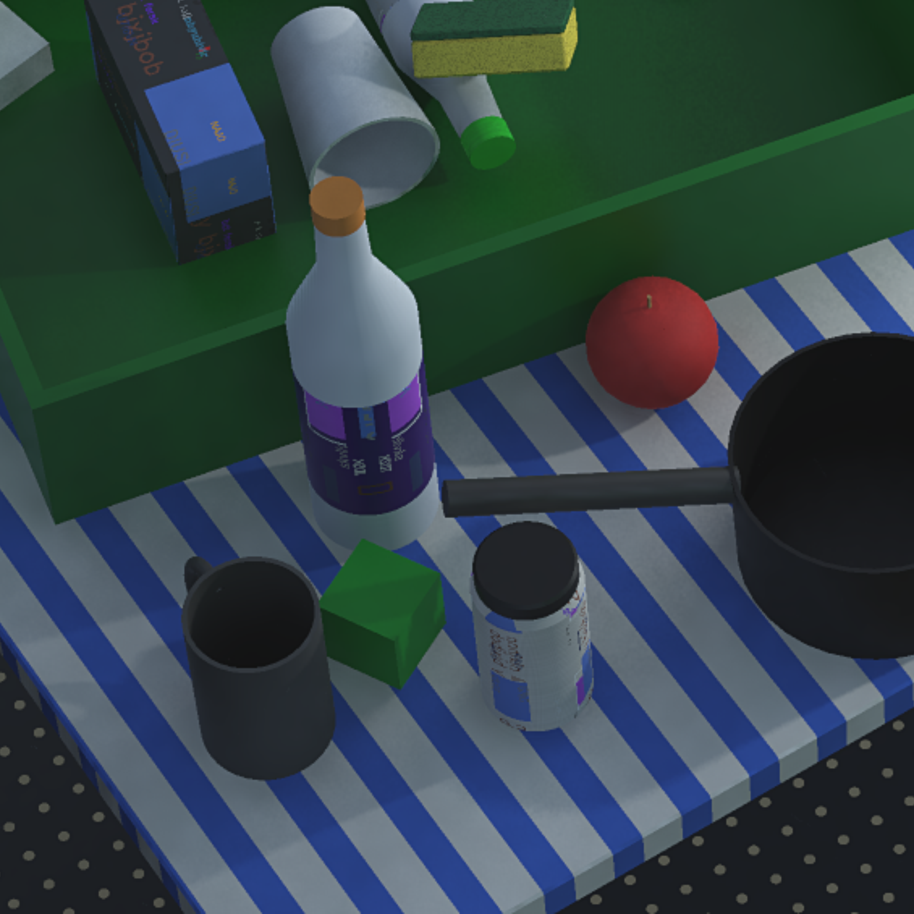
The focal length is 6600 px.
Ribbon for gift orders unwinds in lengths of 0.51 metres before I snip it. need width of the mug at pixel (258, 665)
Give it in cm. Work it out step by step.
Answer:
Distance ~ 374.5 cm
Edges: (192, 674), (325, 654)
Size in pixels = sqrt((325 - 192)**2 + (674 - 654)**2) = 134 px
True size = distance * size in pixels / focal length = 374.5 * 134 / 6600 = 7.6 cm
